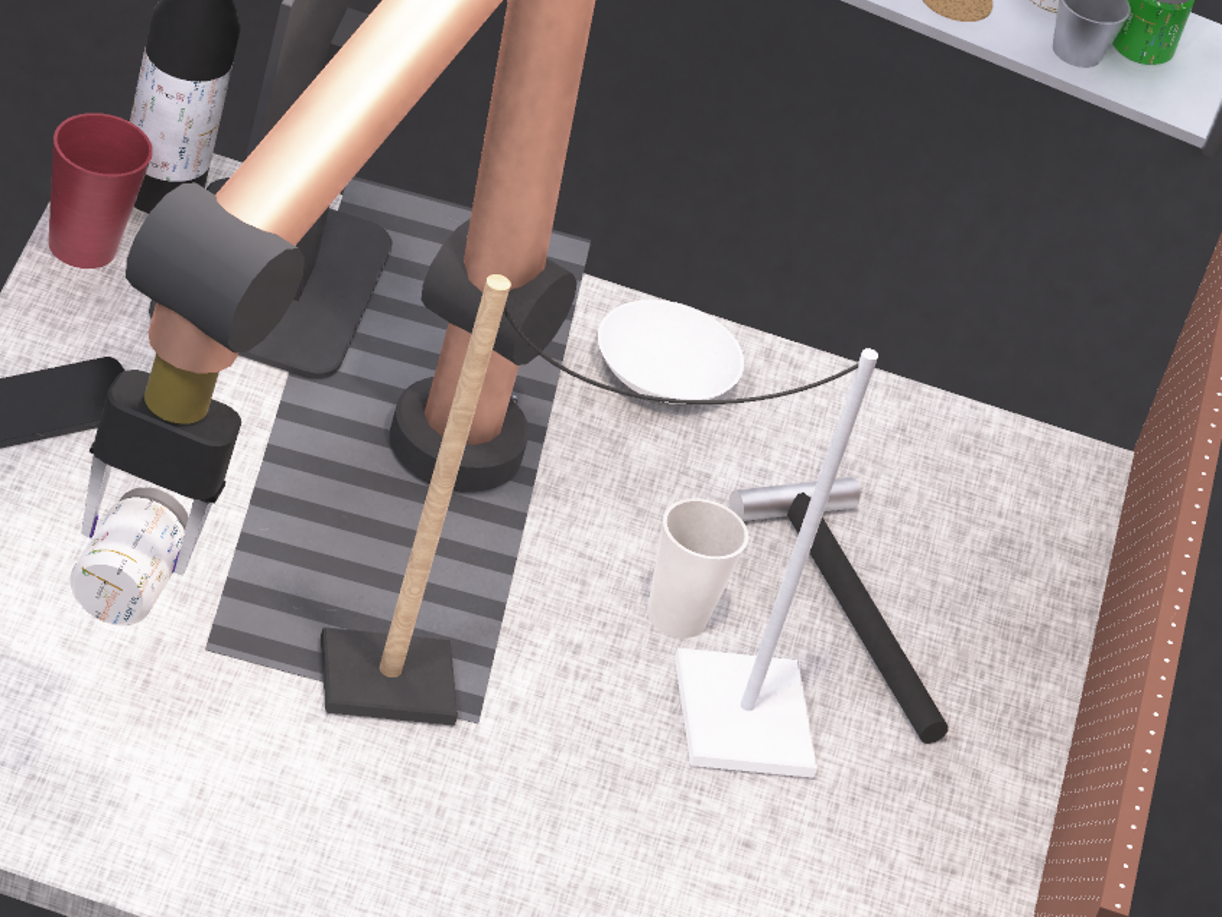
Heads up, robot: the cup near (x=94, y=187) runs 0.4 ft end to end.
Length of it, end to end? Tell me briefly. 0.4 ft.
